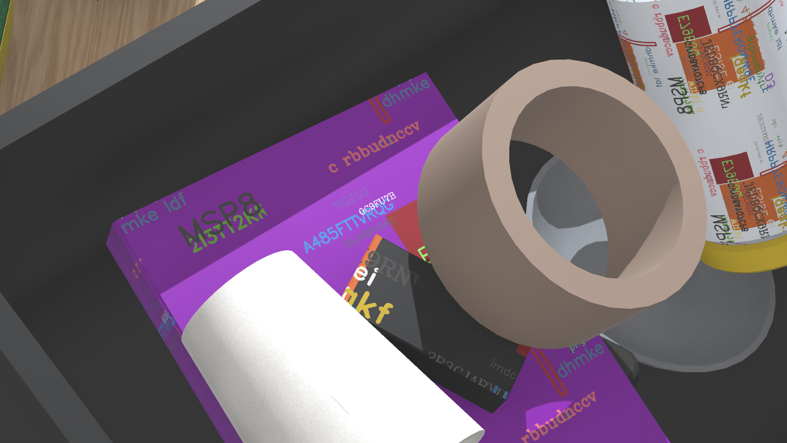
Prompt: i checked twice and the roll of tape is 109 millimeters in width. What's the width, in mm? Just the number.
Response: 109

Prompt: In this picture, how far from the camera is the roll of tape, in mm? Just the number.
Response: 567

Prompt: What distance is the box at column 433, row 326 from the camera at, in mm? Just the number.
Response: 536

